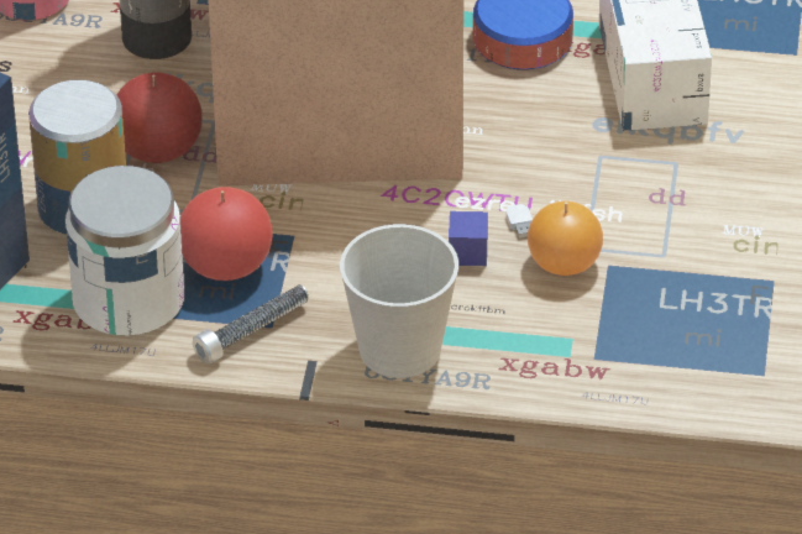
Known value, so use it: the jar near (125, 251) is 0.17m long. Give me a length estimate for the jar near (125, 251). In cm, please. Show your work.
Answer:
Physical span = 17.0 cm, as given
So the length is 17.0 cm.
